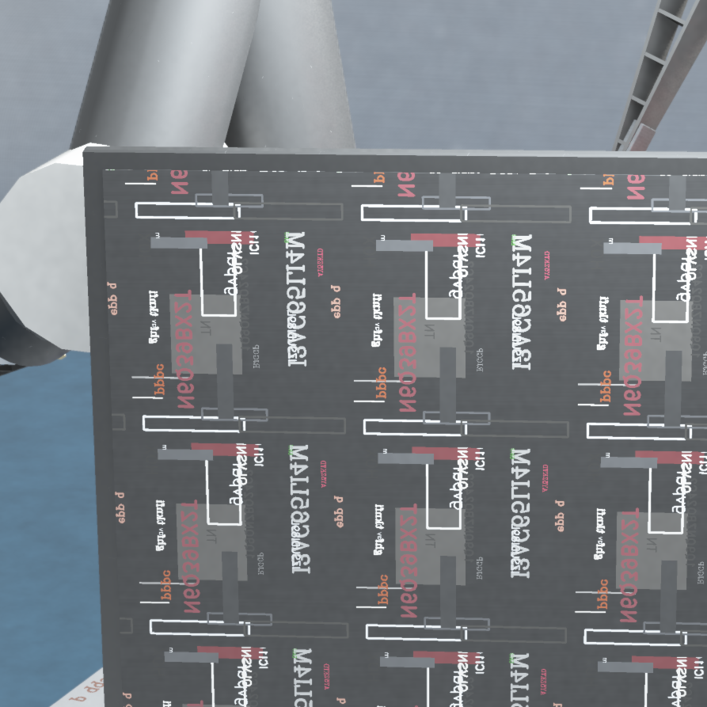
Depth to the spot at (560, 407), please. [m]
1.46 m

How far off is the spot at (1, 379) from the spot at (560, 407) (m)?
3.3 m

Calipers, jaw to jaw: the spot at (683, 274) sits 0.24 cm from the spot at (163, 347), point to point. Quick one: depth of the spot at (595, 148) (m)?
5.09 m

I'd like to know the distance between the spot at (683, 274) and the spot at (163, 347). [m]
About 0.24 m, going by the photo. Is 0.24 cm a typo?

